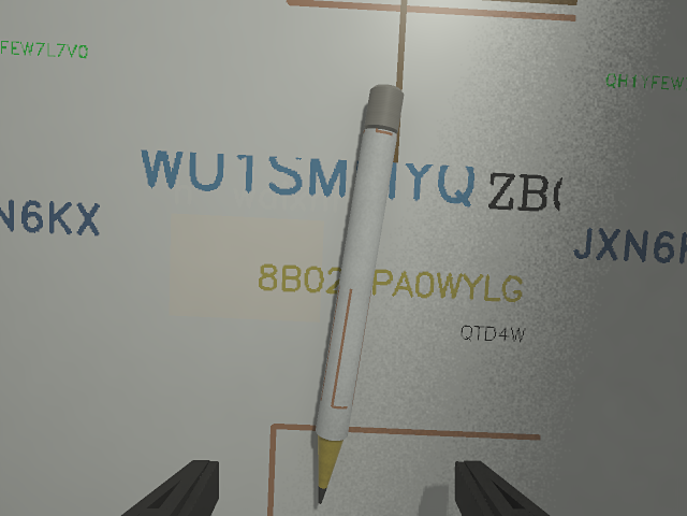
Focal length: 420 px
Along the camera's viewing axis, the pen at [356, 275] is 11 cm out.
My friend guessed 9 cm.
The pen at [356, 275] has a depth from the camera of 11 cm.
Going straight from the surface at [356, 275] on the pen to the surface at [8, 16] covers 12 cm.
